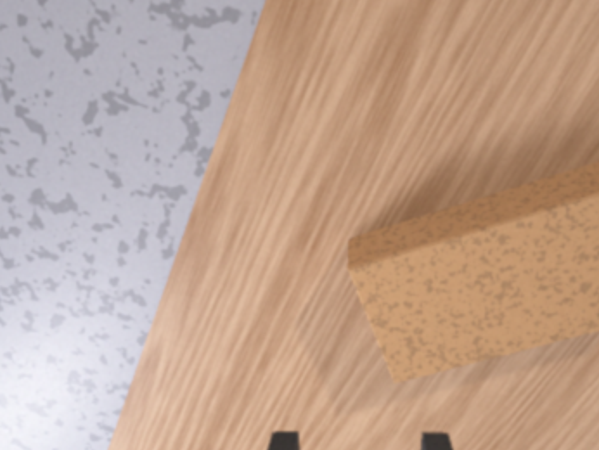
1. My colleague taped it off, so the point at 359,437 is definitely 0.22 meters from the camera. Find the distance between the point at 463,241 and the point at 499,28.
0.063 meters
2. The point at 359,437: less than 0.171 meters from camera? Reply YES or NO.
NO
